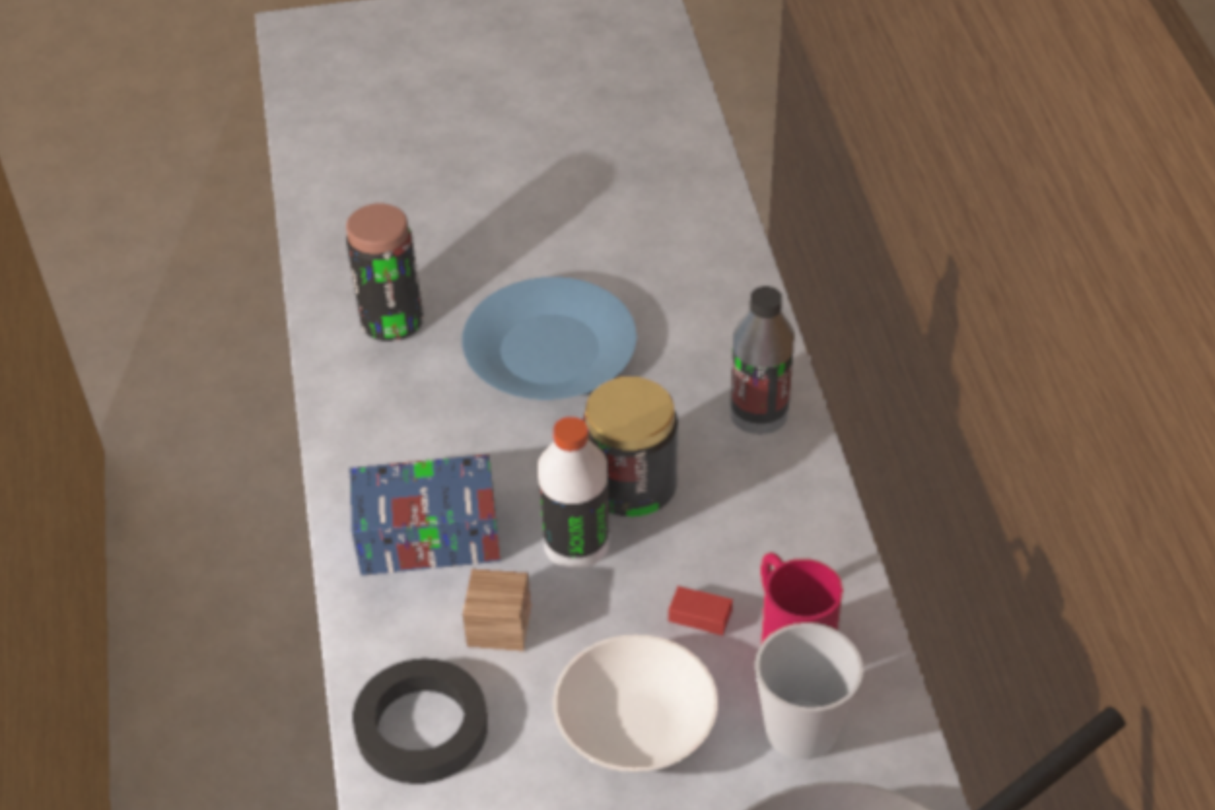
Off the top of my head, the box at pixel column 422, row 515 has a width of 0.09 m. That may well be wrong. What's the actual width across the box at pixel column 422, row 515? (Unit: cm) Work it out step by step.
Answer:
Depth ≈ 162.4 cm
Edges: (353, 522), (494, 507)
Size in pixels = √((494 - 353)² + (522 - 507)²) = 142 px
Focal length ≈ 1810 px
Real size = depth · size in pixels / focal length = 162.4 · 142 / 1810 = 12.7 cm
